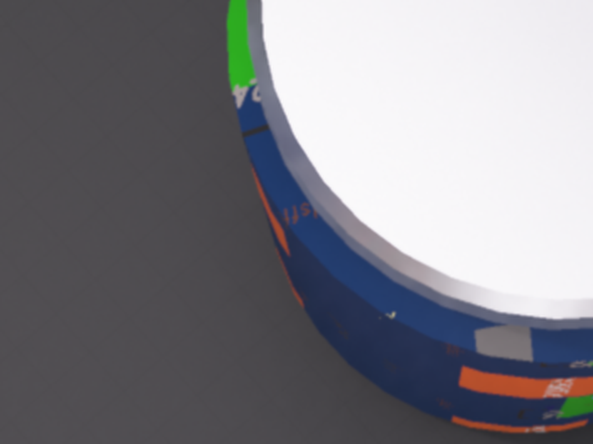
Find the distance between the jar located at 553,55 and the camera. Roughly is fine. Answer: 34 centimetres.
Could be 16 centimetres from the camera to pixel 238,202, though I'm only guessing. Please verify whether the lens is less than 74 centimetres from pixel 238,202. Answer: Yep.
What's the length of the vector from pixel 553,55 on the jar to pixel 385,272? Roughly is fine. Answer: 3 centimetres.
